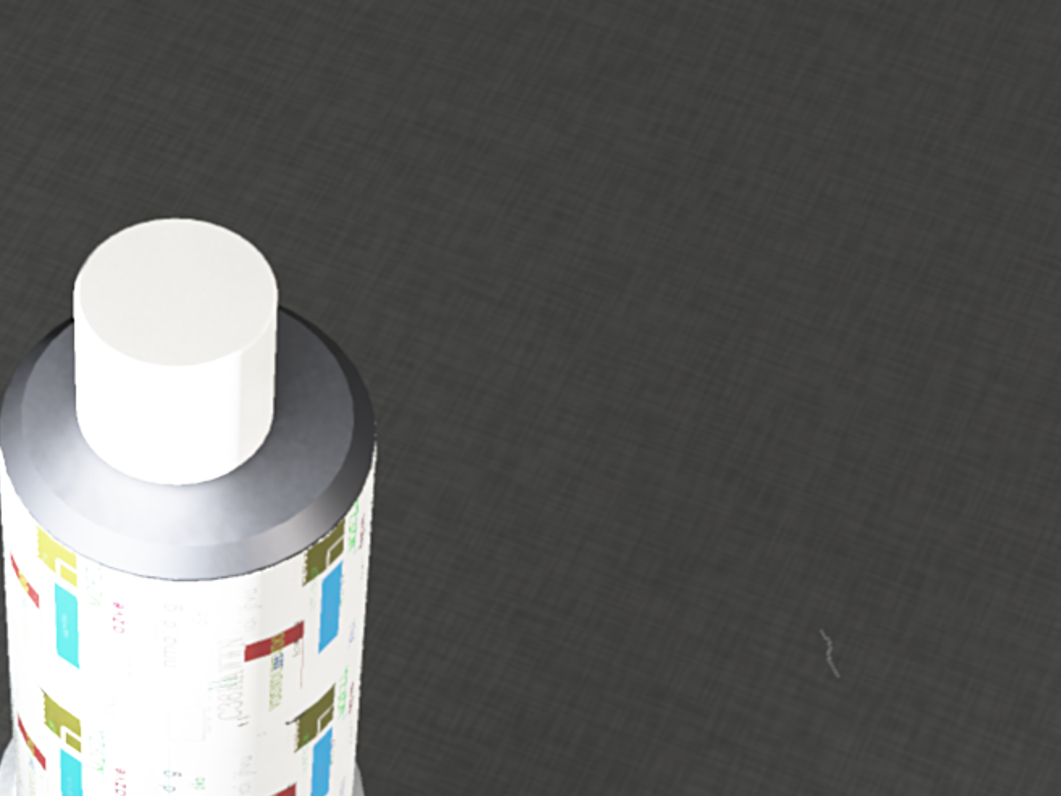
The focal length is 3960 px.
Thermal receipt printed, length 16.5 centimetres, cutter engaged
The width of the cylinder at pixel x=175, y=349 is 3.3 centimetres.
